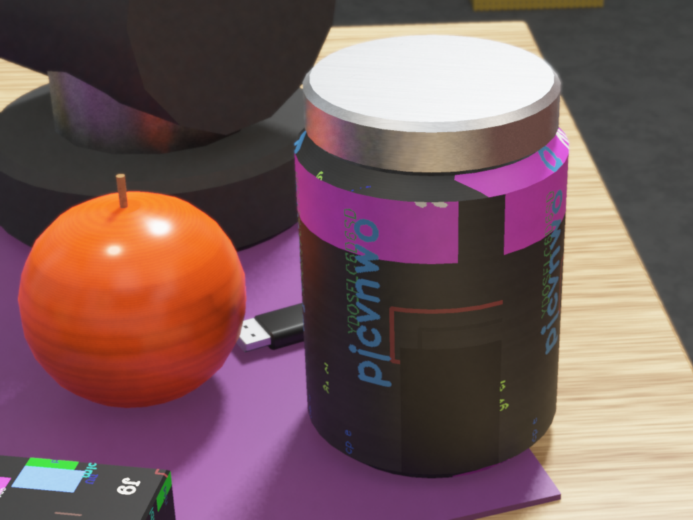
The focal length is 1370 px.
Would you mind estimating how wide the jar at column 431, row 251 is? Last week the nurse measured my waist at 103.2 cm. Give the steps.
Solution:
Distance from the camera ≈ 38.2 cm
Edge pixels: (299, 256), (563, 256)
Apparent size = 563 − 299 = 264 px
True size = distance from the camera × apparent size ÷ focal length = 38.2 × 264 ÷ 1370 = 7.4 cm
